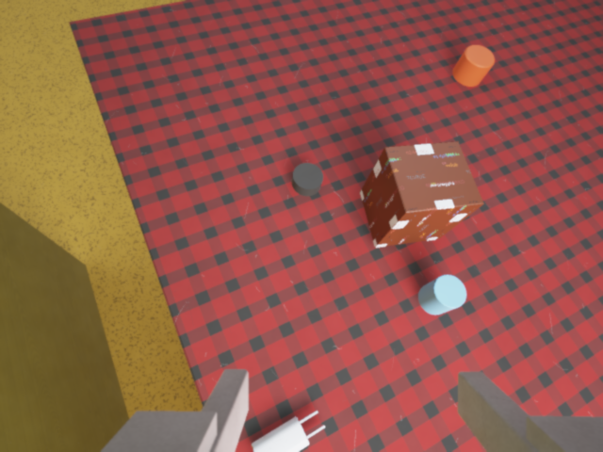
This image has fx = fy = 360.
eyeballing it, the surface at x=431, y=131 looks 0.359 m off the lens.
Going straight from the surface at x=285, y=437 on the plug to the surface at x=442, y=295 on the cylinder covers 0.188 m.
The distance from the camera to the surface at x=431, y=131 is 0.474 m.
